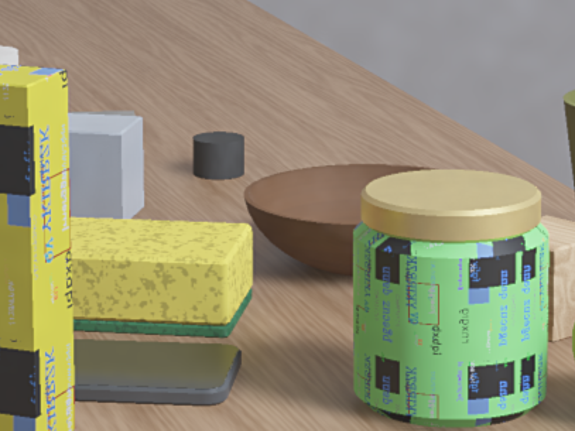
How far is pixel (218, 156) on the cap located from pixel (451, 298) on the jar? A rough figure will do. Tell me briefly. 48 cm
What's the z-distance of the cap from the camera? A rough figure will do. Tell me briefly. Estimated at 174 cm.
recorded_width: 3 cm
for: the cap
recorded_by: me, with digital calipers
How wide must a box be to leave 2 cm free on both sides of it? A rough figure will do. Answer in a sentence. That would be 7 cm.
